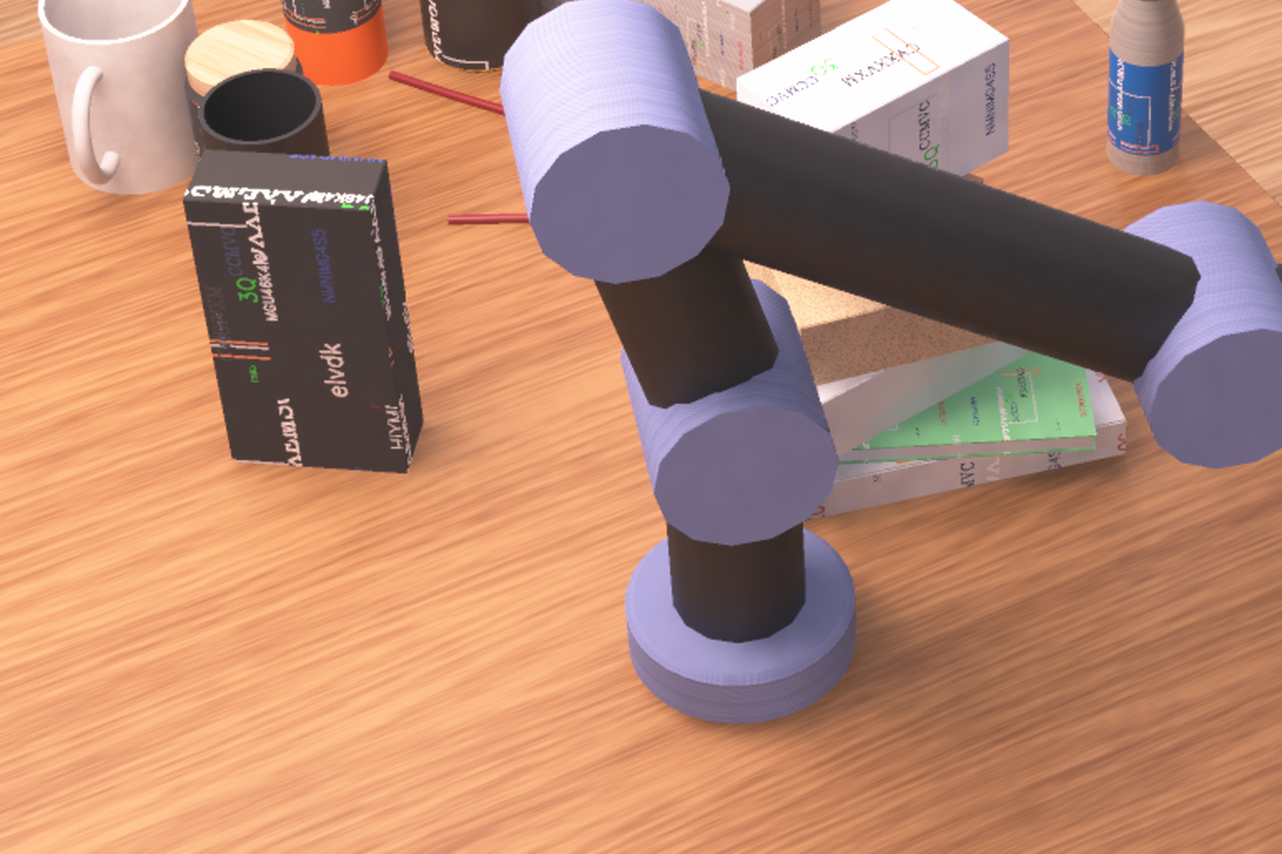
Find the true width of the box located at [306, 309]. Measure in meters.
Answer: ~0.1 meters
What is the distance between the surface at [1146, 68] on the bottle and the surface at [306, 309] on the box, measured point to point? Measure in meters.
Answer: ~0.5 meters
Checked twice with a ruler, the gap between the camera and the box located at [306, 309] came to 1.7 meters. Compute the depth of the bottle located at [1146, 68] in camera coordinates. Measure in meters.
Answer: ~1.89 meters
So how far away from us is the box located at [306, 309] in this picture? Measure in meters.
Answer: 1.7 meters
